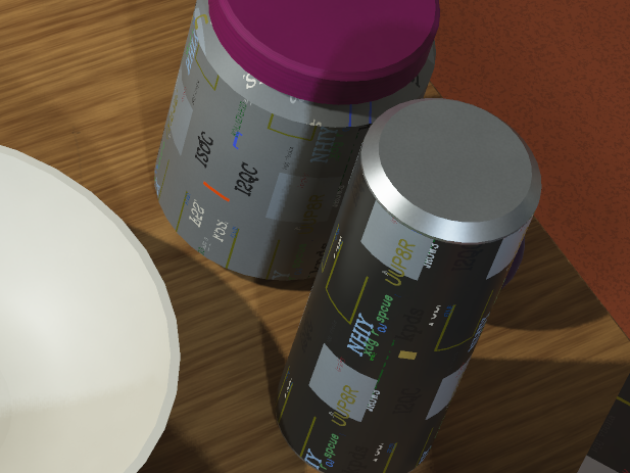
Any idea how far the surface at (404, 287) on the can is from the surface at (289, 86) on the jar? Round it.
approx. 9 centimeters
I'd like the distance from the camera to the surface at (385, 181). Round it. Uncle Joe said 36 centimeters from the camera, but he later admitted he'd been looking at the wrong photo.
approx. 73 centimeters
